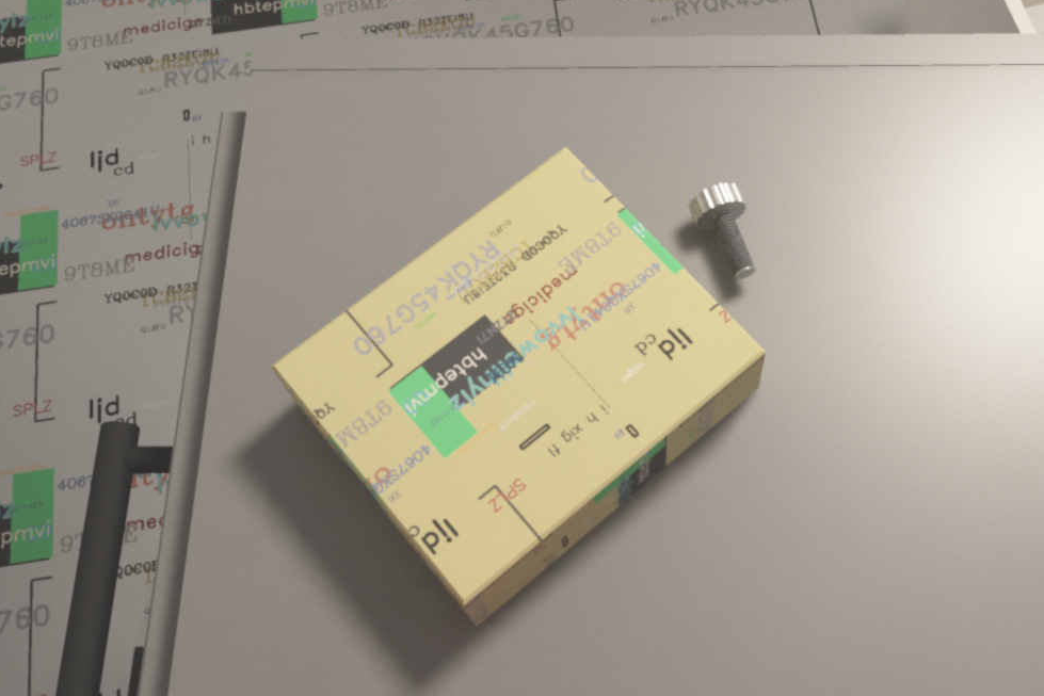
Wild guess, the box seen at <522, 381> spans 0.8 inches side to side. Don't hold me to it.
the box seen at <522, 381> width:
3.6 inches
